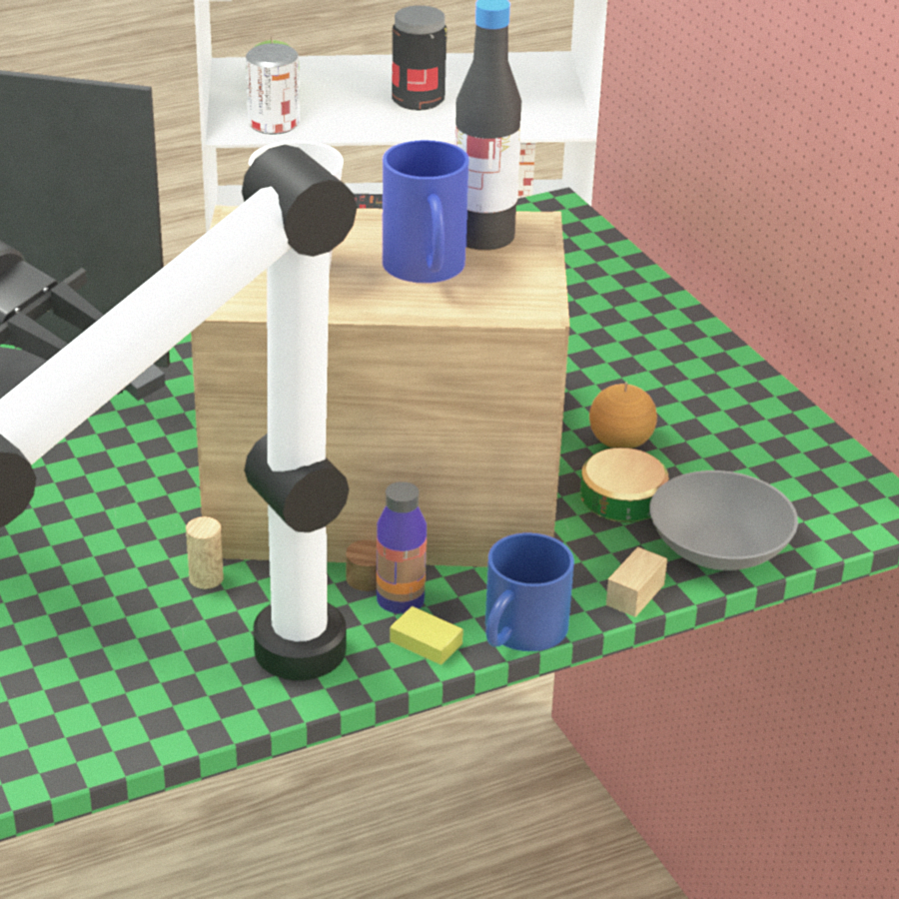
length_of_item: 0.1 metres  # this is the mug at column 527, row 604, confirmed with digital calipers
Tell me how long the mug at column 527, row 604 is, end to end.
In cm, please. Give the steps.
Physical size ~ 10.0 cm, as given
No estimate is needed, so the answer is 10.0 cm.
